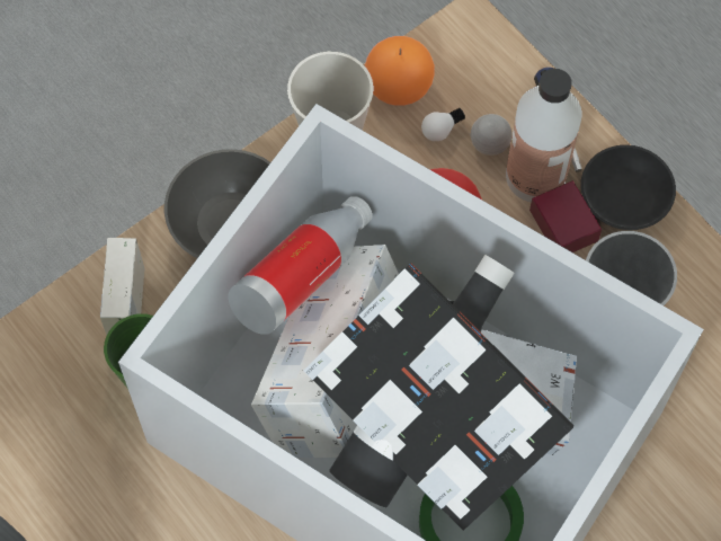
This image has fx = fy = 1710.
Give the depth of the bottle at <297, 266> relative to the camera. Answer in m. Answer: 1.53
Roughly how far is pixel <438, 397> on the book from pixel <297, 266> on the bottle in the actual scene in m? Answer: 0.19
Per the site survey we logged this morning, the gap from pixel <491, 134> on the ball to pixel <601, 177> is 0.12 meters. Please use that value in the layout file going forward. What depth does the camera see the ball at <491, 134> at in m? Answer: 1.7
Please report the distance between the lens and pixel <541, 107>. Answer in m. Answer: 1.57
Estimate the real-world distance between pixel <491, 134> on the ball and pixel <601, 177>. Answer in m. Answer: 0.12
